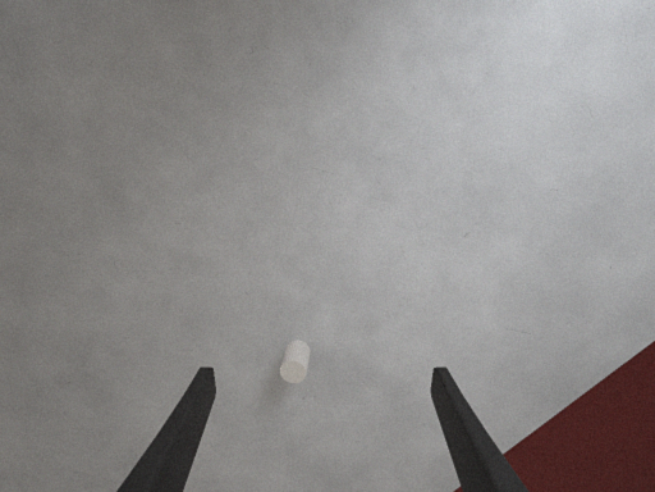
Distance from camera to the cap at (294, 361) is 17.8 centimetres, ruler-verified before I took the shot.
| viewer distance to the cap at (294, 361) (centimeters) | 17.8 |
